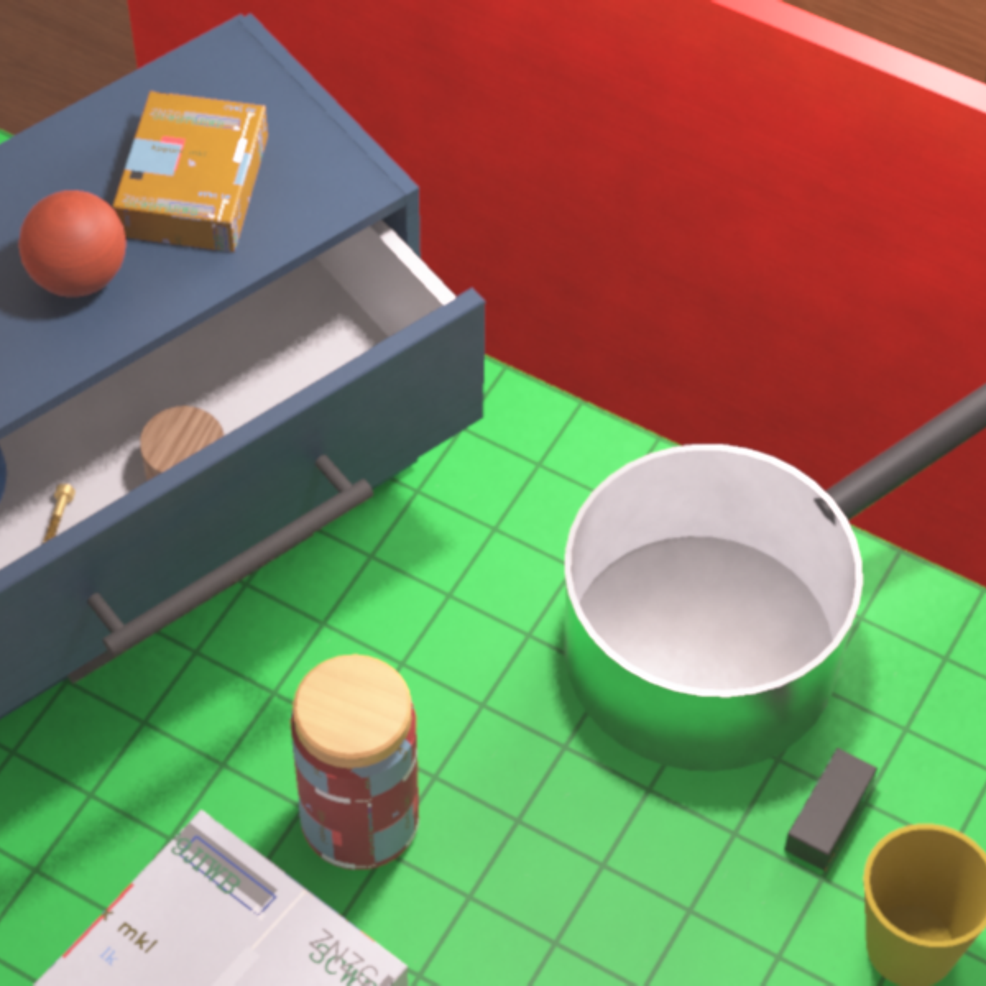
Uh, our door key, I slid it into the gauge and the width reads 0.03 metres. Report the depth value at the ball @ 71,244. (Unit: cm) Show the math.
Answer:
True size ≈ 5.5 cm
Edge pixels: (18, 243), (124, 243)
Size in pixels = 124 − 18 = 106 px
Focal length ≈ 2660 px
Depth = focal length × true size ÷ size in pixels = 2660 × 5.5 ÷ 106 = 138.0 cm
